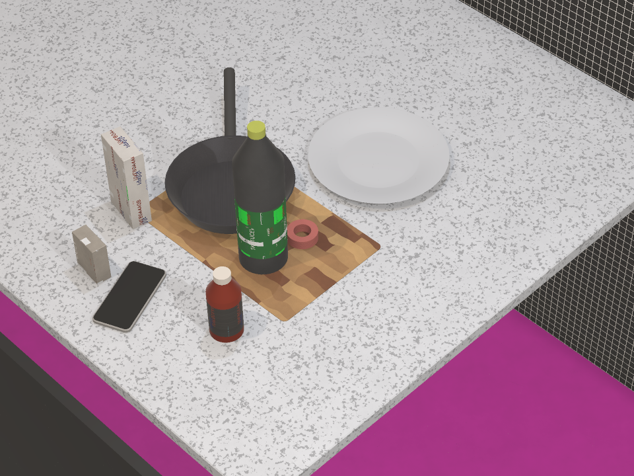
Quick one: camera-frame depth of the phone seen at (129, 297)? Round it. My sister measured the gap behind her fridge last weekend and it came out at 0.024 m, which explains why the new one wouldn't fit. Depth: 2.7 m.
